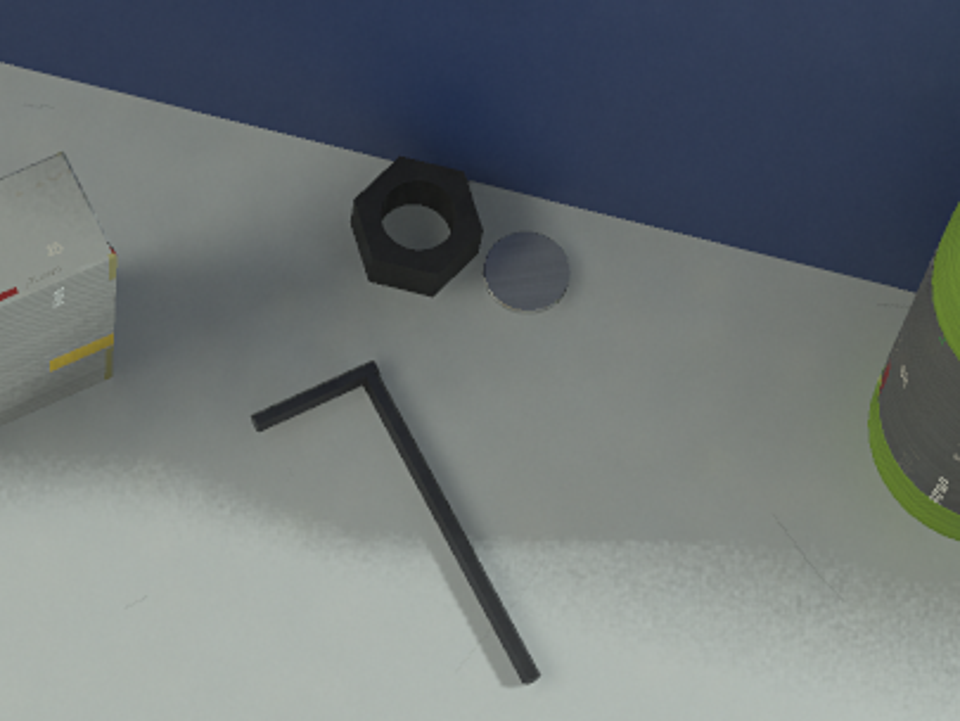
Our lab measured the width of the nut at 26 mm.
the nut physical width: 26 mm
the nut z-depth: 971 mm
